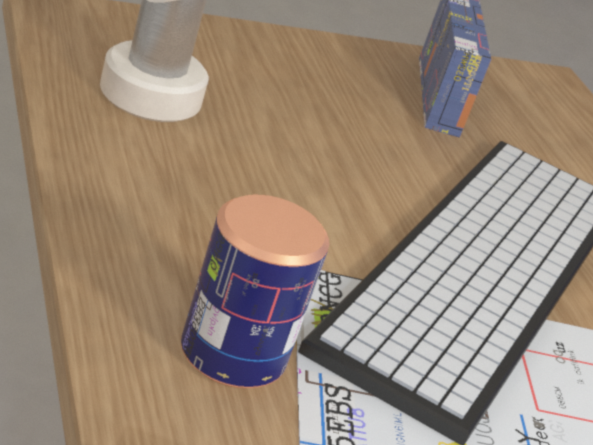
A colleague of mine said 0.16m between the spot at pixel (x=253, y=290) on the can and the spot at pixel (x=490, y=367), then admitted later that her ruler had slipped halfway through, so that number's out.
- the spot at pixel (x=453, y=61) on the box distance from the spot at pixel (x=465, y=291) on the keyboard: 0.303m
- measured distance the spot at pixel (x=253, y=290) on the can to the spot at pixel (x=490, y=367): 0.209m
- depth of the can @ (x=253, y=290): 0.763m
